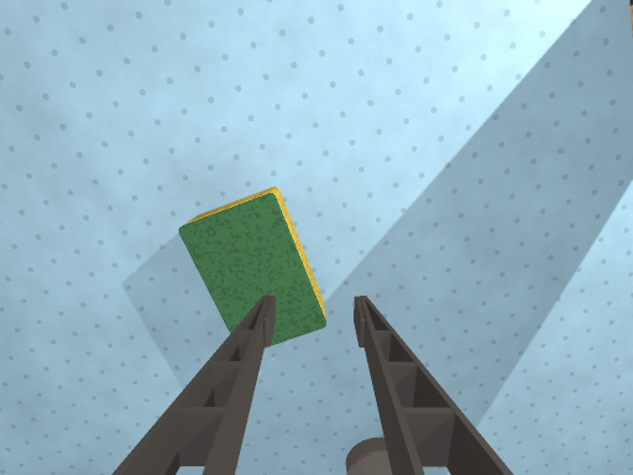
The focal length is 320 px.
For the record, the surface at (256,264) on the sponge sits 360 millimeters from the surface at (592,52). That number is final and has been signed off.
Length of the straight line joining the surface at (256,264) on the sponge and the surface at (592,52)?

As the crow flies, the surface at (256,264) on the sponge to the surface at (592,52) is 360 millimeters.

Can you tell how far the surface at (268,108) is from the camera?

The depth of the surface at (268,108) is 298 millimeters.

